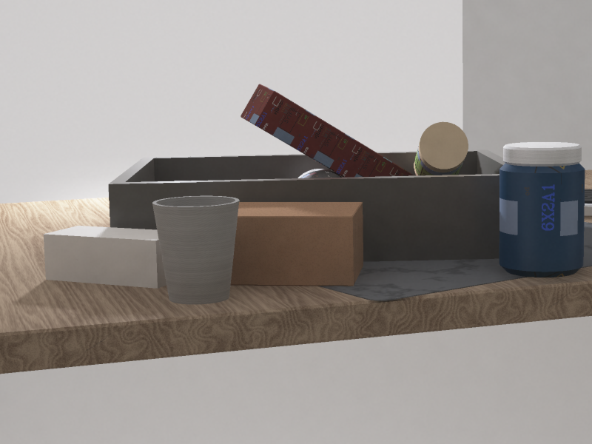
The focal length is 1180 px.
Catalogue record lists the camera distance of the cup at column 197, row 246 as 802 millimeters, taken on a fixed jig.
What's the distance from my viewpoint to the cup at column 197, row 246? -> 802 millimeters
